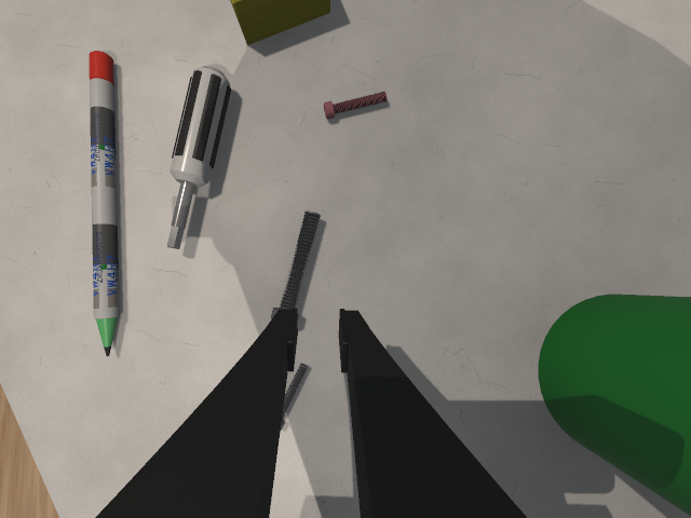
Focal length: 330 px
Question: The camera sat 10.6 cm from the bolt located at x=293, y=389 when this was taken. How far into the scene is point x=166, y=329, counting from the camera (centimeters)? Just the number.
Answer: 10.9

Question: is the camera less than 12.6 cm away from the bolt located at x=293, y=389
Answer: yes

